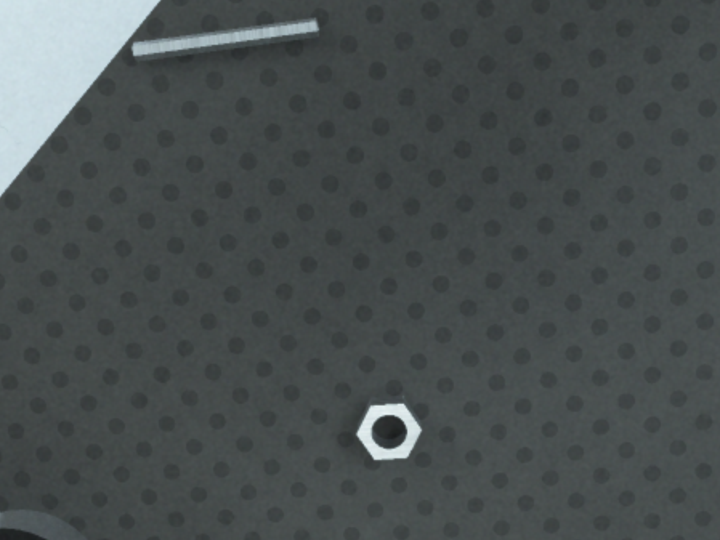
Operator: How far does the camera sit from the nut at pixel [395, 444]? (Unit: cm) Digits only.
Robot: 27.9
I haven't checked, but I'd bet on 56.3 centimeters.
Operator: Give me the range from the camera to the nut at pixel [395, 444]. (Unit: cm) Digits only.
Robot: 27.9
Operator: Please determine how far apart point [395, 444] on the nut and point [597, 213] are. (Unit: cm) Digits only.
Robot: 10.5
